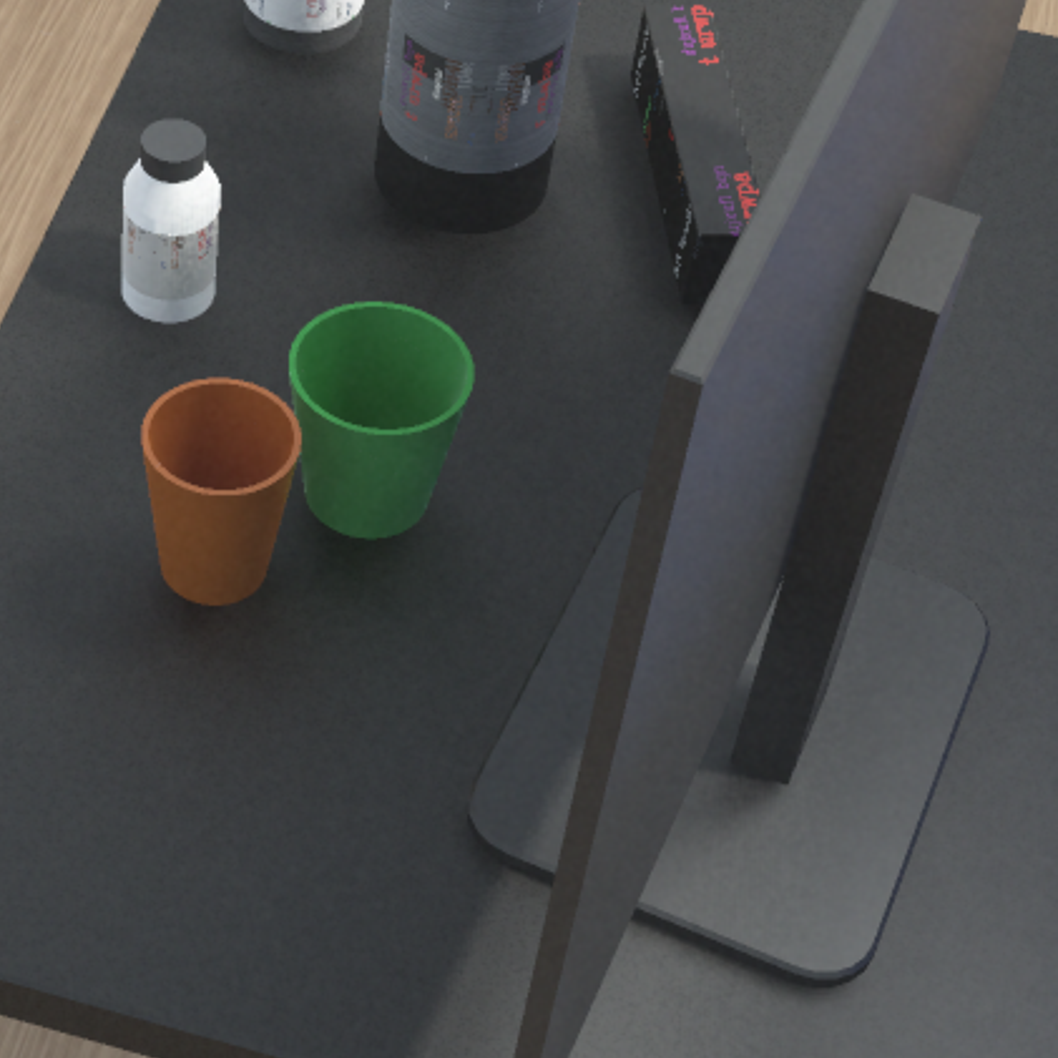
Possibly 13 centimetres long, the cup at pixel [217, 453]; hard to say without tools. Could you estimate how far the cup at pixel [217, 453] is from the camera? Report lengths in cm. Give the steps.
Actual size ~ 9.5 cm
Edge pixels: (212, 380), (245, 597)
Size in the image = sqrt((245 - 212)**2 + (597 - 380)**2) = 219 px
Focal length ~ 2730 px
Depth = focal length * actual size / size in the image = 2730 * 9.5 / 219 = 118.4 cm
